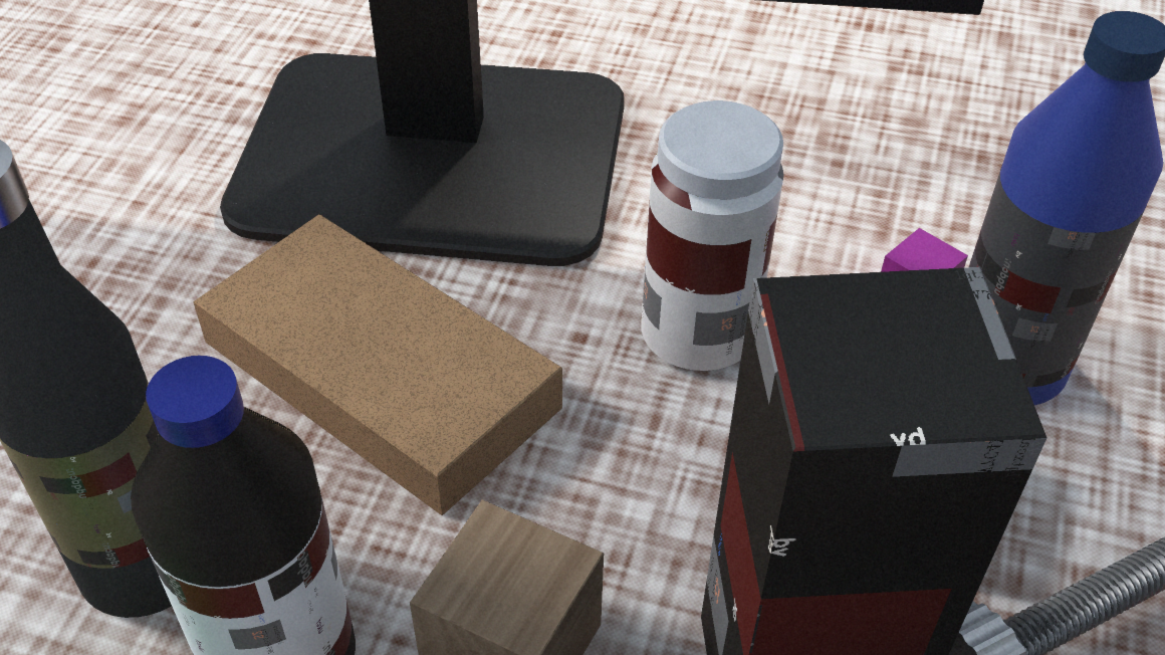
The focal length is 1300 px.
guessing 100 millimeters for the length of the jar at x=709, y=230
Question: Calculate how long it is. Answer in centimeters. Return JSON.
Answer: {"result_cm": 13.5}

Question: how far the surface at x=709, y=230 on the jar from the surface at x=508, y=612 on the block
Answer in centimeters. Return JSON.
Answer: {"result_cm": 20}

